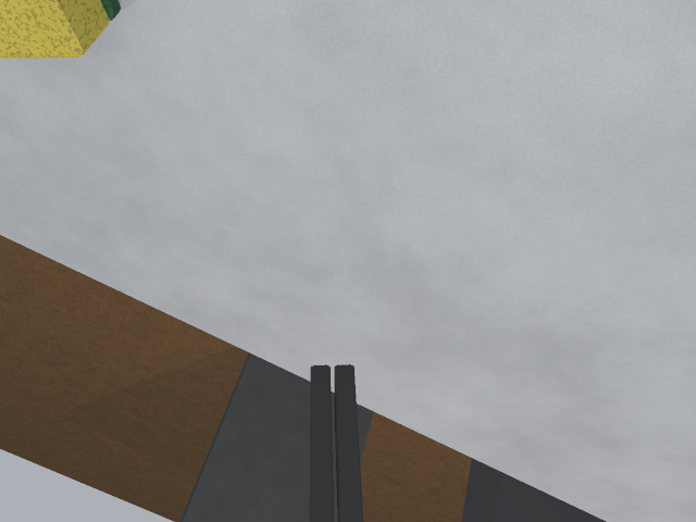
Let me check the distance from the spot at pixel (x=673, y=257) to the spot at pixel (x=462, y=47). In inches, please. 3.9
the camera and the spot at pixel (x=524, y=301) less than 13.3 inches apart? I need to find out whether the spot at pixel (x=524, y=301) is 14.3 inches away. Yep.
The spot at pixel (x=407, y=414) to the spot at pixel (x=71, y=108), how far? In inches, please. 8.6
